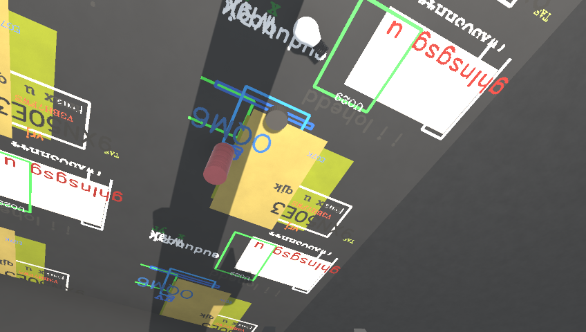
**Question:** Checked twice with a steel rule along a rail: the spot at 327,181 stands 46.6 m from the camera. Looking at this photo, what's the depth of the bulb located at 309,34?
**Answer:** 32.6cm

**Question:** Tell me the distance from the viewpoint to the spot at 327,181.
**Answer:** It looks closer to 46.6cm, so I'd double-check that 46.6 m.

